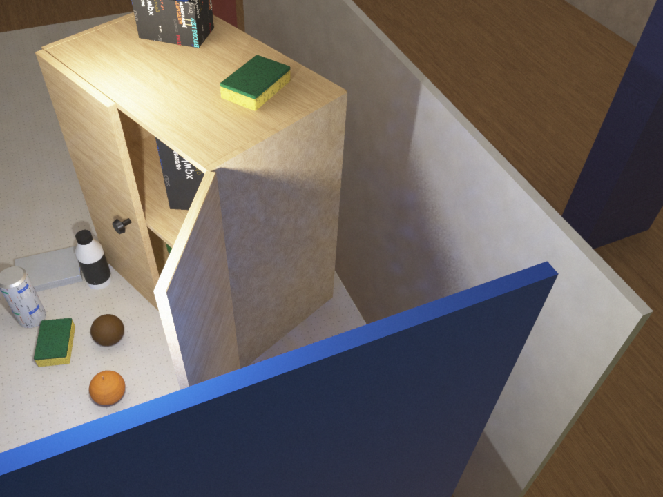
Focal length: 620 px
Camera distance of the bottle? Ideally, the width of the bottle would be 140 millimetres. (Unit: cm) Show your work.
Real size ~ 4.9 cm
Edges: (79, 263), (103, 254)
Size in pixels = sqrt((103 - 79)**2 + (263 - 254)**2) = 26 px
Depth = focal length * real size / size in pixels = 620 * 4.9 / 26 = 116.8 cm
